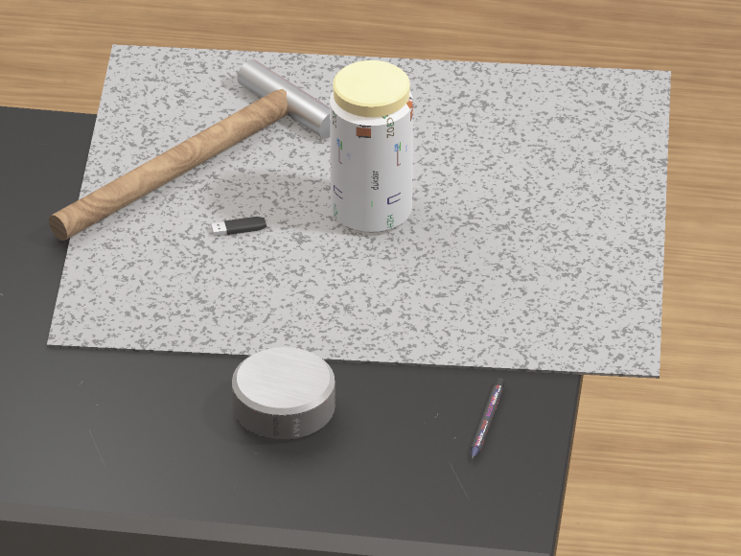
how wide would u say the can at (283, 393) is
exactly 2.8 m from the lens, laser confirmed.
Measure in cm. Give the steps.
Distance = 280.0 cm (from the question)
Edge pixels: (232, 393), (335, 393)
Apparent span = 335 - 232 = 103 px
Focal length ~ 3980 px
Actual span = distance * apparent span / focal length = 280.0 * 103 / 3980 = 7.2 cm
